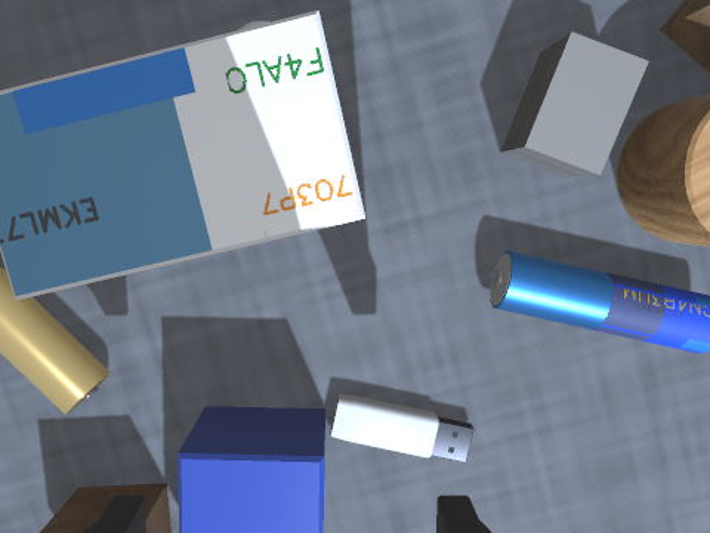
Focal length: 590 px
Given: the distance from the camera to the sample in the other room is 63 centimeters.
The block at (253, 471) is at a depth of 16 centimeters.
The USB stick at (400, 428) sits 19 centimeters from the camera.
